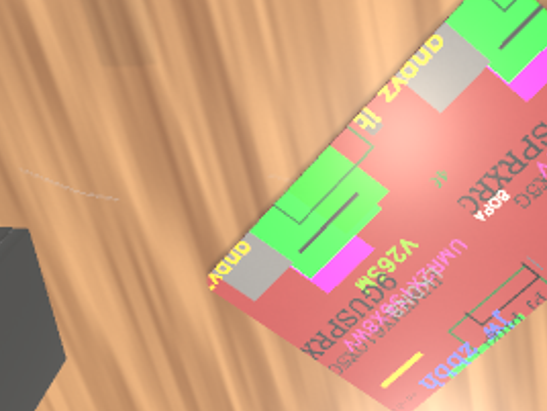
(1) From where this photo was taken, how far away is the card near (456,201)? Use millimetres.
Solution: Approx. 137 millimeters
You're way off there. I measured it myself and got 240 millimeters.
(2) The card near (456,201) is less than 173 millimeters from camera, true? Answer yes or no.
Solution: No
